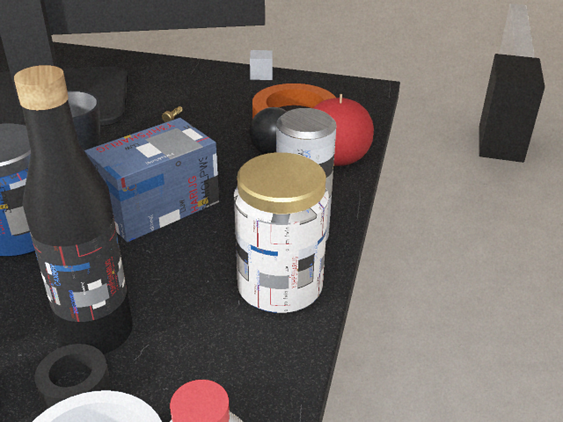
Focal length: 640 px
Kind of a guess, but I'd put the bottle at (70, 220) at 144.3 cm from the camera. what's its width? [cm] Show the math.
Distance: about 45.4 cm
Edge pixels: (27, 218), (110, 202)
Size in the image = sqrt((110 - 27)^2 + (218 - 202)^2) = 85 px
Actual size = distance * size in the image / focal length = 45.4 * 85 / 640 = 6.0 cm
